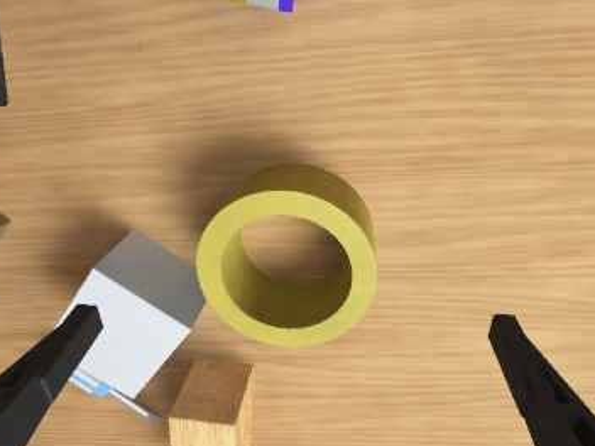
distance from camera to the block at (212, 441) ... 30 cm.
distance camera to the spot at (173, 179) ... 28 cm.
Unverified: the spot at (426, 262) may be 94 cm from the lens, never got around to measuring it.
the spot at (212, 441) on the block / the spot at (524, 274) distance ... 24 cm.
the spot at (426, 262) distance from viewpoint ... 28 cm.
